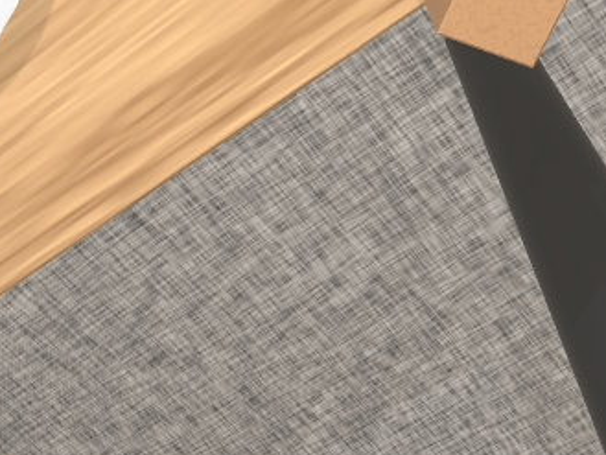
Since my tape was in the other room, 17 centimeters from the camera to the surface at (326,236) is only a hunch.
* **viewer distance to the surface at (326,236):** 132.1 centimeters
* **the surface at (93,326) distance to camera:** 140.4 centimeters
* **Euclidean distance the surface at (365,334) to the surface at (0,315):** 54.1 centimeters
